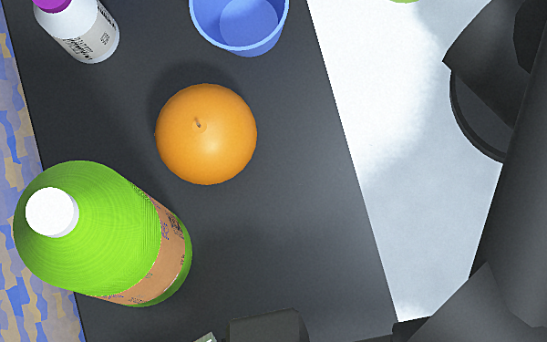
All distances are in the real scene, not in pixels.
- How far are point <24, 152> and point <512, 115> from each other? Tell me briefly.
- About 95.4 cm, straight-line.
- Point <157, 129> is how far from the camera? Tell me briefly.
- The camera is 119.4 cm from point <157, 129>.
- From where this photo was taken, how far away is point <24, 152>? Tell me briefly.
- Somewhere near 191.6 cm.
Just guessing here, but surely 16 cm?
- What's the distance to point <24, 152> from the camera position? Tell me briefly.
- I'd estimate 191.6 cm.
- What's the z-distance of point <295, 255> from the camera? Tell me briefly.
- Estimated at 122.5 cm.
